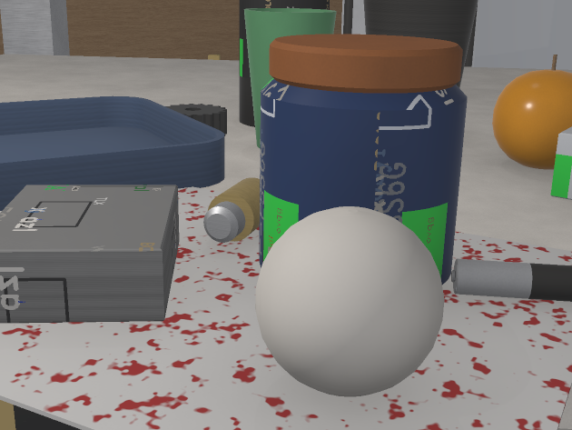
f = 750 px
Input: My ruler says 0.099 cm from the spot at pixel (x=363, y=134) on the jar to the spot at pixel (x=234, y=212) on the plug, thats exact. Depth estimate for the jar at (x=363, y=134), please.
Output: 0.264 m.
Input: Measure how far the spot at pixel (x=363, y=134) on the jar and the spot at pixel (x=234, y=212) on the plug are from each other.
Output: I think there's been a mix-up: it looks like 0.099 m, not 0.099 cm.
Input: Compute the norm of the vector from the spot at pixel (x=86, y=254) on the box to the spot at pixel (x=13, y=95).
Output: 0.565 m.
